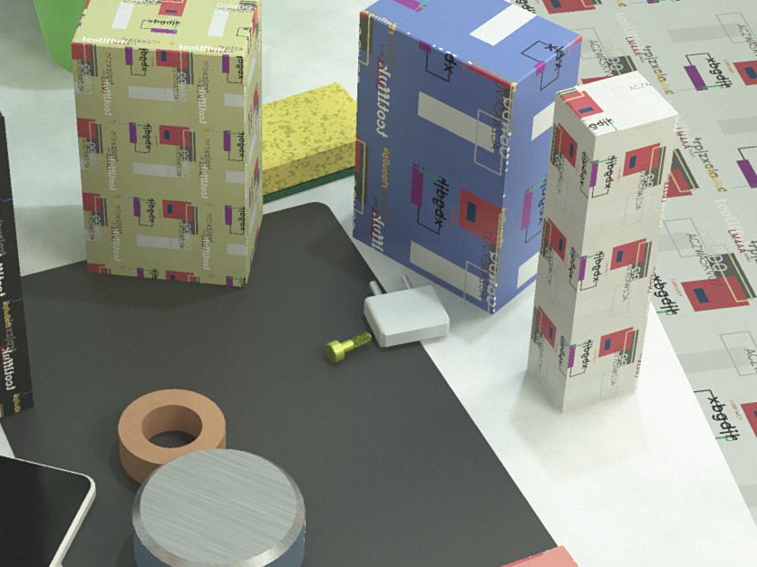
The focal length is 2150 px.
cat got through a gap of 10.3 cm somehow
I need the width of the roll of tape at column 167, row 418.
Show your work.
Depth ≈ 111.9 cm
Edge pixels: (119, 448), (218, 408)
Size in the image = √((218 - 119)² + (448 - 408)²) = 107 px
Physical size = depth · size in the image / focal length = 111.9 · 107 / 2150 = 5.6 cm
